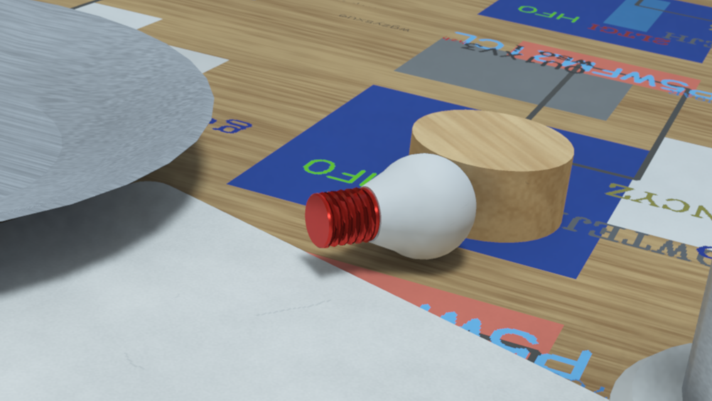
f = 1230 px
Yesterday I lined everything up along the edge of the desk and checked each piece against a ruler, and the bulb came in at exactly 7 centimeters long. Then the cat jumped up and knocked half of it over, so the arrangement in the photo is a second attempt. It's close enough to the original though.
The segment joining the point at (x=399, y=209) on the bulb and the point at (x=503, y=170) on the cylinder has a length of 6 centimeters.
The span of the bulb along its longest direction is 7 centimeters.
